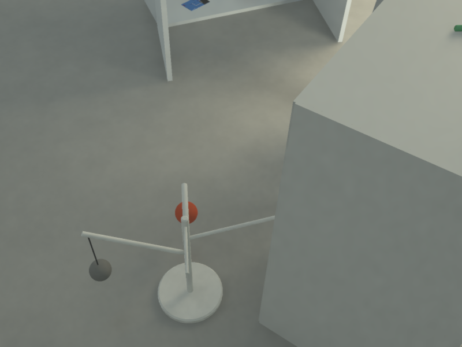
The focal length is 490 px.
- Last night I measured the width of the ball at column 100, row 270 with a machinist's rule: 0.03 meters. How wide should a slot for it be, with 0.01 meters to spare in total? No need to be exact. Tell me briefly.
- It works out to 0.04 meters.
